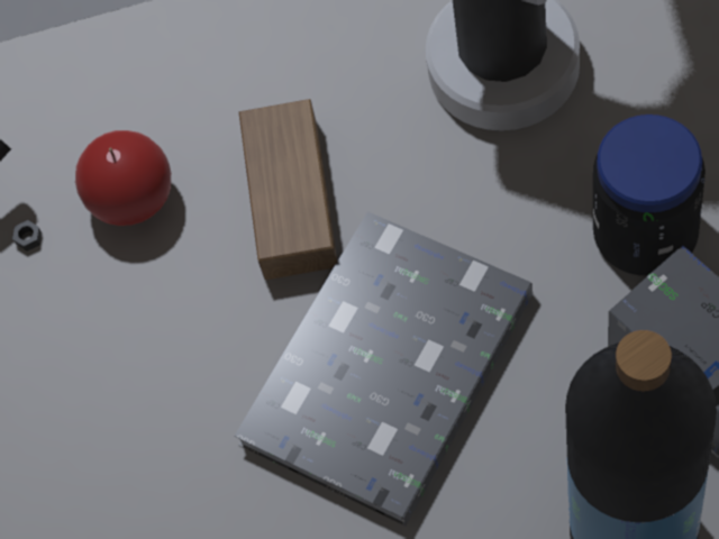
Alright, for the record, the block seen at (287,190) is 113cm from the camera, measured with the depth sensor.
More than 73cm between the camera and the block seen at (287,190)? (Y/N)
Y

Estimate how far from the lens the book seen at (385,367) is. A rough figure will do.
around 109cm

